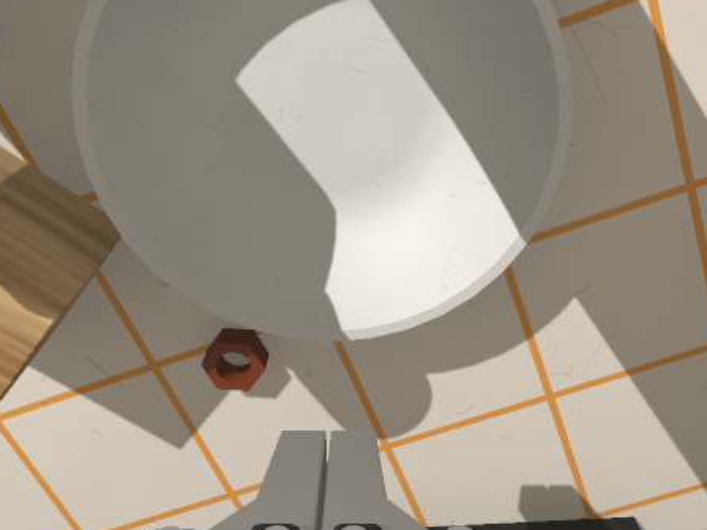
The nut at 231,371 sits 22 cm from the camera.
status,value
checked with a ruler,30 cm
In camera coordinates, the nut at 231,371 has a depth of 30 cm.
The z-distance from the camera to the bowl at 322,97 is 25 cm.
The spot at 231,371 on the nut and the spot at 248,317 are 6 cm apart.
